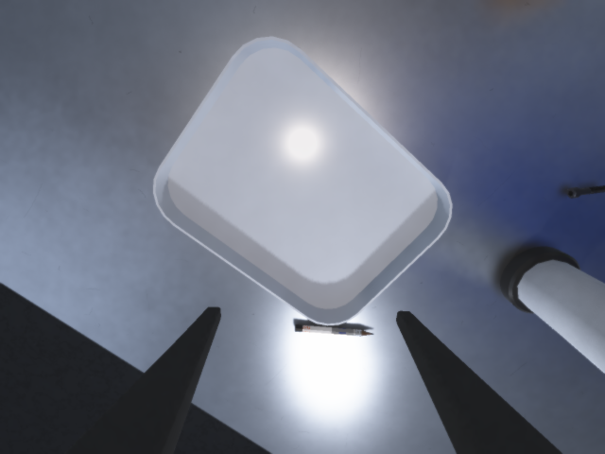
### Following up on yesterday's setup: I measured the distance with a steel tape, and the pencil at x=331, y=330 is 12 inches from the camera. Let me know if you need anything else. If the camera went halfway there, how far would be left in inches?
6 inches

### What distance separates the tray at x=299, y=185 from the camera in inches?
roughly 10.2 inches

